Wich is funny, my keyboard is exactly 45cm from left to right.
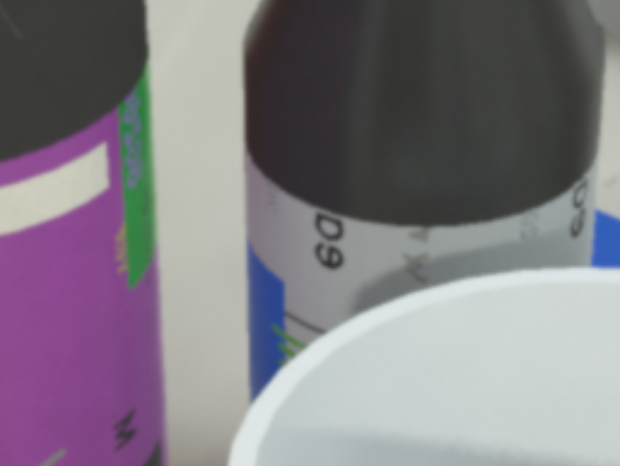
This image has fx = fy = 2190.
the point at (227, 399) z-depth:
41cm
